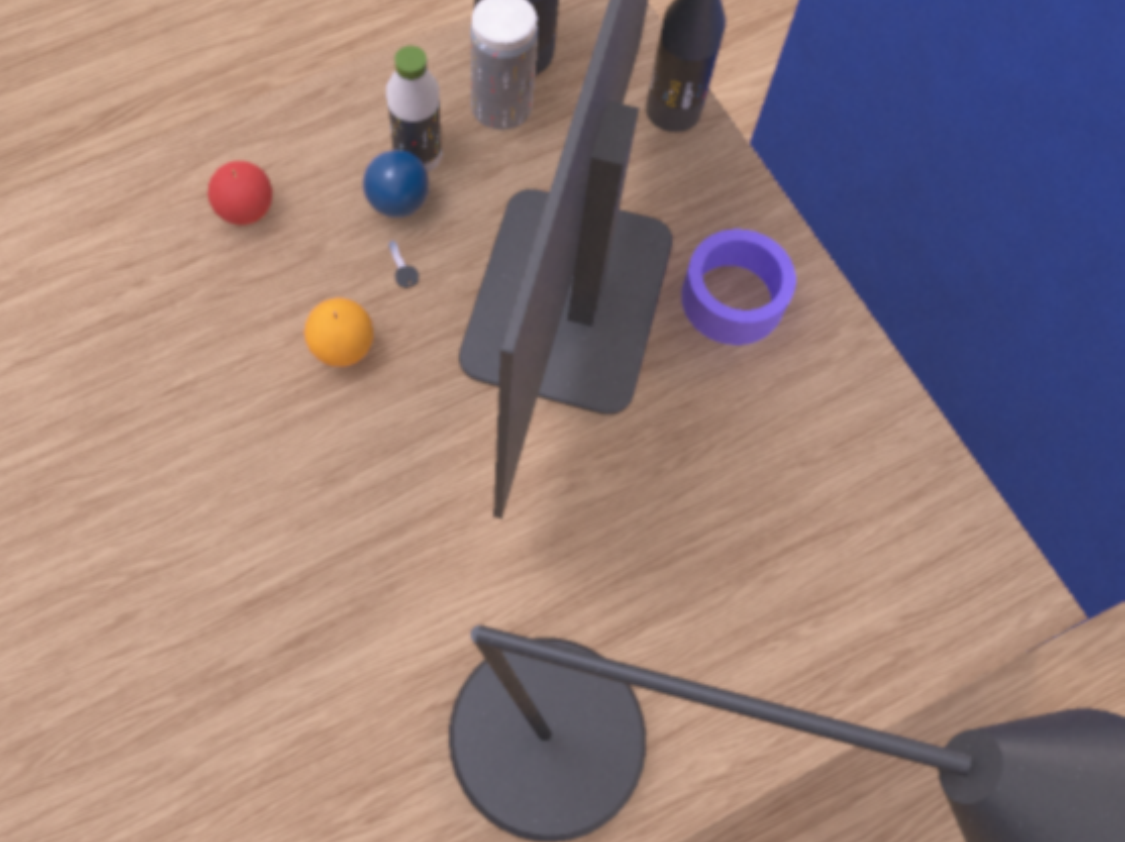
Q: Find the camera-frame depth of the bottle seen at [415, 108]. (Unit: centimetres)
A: ~115.3 cm
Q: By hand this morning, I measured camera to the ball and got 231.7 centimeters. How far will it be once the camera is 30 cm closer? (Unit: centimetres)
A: 201.7 cm
